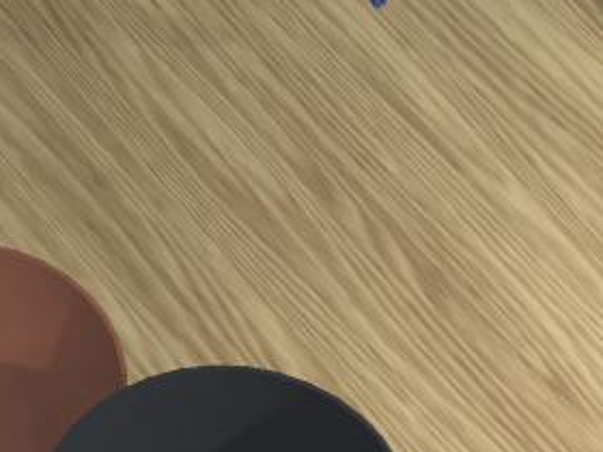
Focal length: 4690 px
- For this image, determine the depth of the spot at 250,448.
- ~2.54m.
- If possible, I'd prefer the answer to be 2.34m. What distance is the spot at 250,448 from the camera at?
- ~2.54m.
